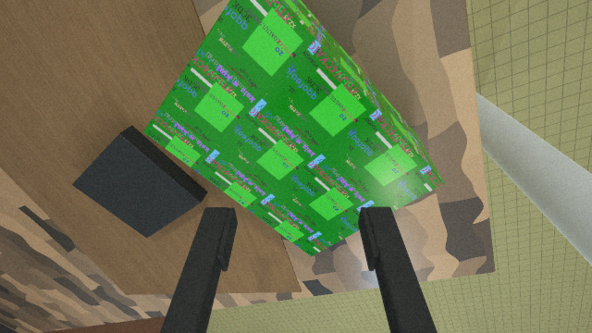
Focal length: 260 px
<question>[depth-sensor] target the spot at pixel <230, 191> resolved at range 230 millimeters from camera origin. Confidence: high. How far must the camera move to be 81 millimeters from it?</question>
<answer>149 millimeters</answer>
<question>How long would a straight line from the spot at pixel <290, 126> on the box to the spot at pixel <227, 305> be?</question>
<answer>About 473 millimeters</answer>
